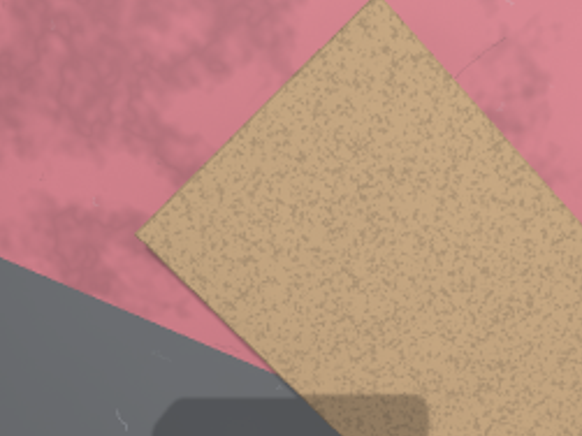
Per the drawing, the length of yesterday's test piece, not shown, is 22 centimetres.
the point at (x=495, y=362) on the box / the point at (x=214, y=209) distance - 9.7 centimetres
